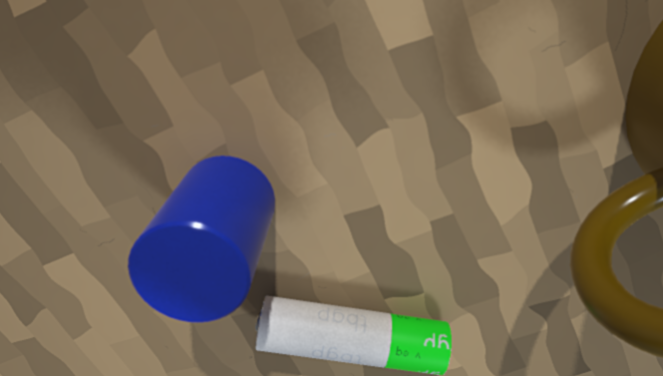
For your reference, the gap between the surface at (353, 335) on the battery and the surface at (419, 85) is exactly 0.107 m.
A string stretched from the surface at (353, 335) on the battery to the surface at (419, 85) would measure 0.107 m.
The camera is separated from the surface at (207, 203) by 0.171 m.
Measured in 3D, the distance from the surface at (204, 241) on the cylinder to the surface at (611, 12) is 0.16 m.
